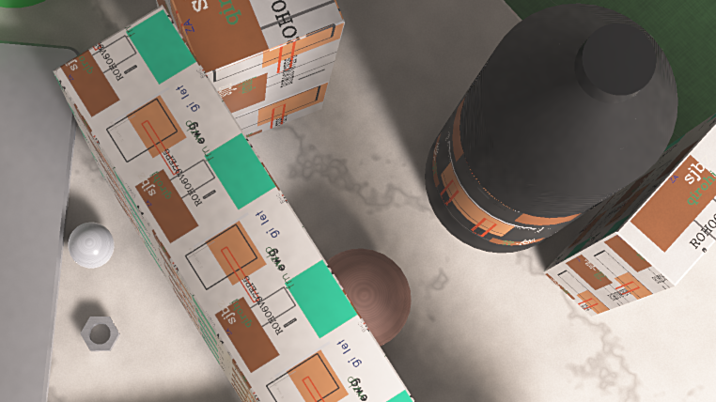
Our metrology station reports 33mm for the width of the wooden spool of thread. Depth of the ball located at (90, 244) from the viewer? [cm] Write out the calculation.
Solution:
Actual size ~ 2.5 cm
Edge pixels: (75, 261), (107, 229)
Size in pixels = sqrt((107 - 75)**2 + (261 - 229)**2) = 45 px
Focal length ~ 1710 px
Depth = focal length * actual size / size in pixels = 1710 * 2.5 / 45 = 95.0 cm
